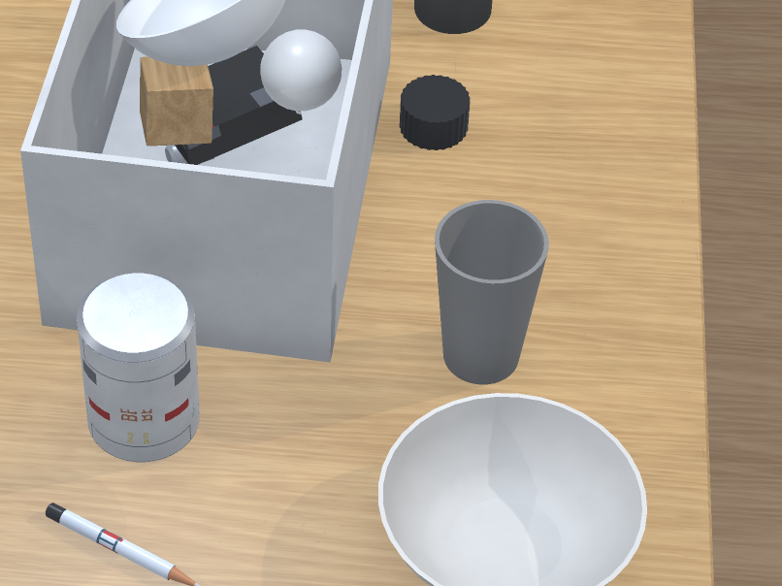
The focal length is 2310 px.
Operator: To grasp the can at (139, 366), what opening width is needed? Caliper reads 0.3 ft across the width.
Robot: 0.3 ft.
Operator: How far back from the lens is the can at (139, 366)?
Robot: 6 ft.
